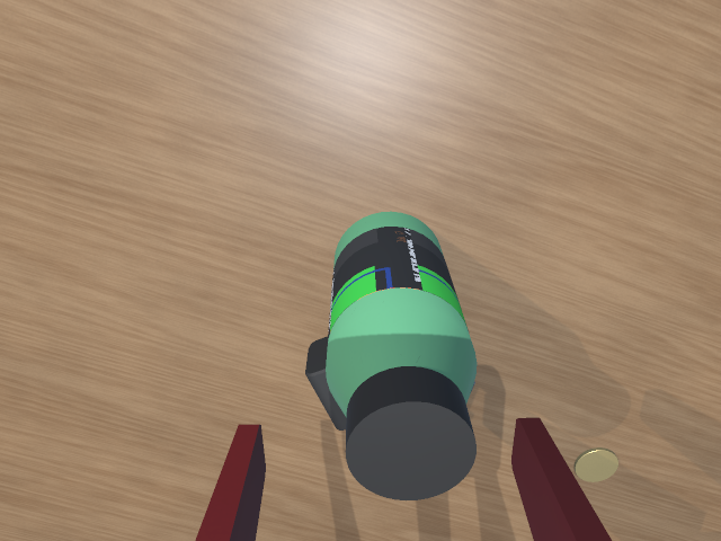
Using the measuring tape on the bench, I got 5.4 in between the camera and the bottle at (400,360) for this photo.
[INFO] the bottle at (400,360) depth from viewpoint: 5.4 in
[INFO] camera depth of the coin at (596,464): 10.4 in
